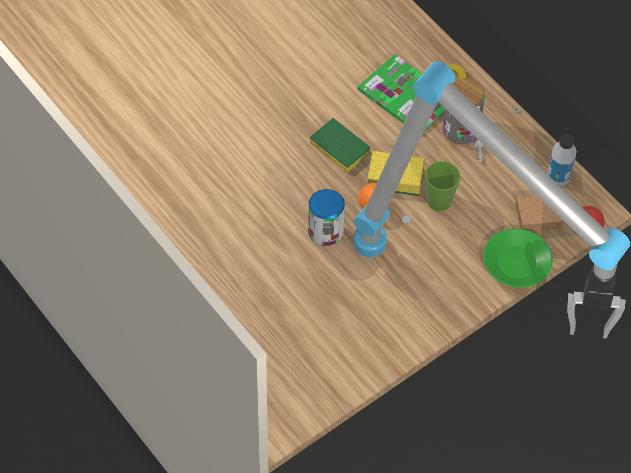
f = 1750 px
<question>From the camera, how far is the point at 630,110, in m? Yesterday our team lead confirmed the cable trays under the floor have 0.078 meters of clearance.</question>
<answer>4.62 meters</answer>
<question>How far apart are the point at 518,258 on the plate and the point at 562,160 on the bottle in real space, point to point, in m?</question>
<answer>0.23 meters</answer>
